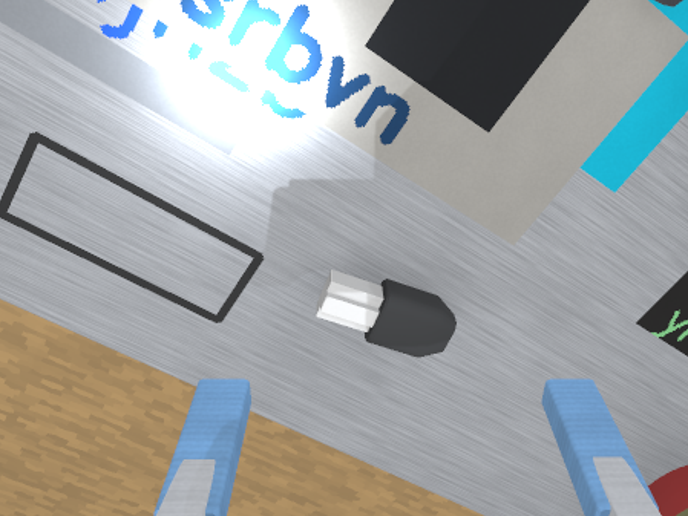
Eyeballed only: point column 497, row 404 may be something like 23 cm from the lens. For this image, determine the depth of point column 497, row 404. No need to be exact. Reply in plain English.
I'd estimate 19 cm.
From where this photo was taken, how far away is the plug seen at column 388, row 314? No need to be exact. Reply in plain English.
Roughly 16 cm from the viewpoint.
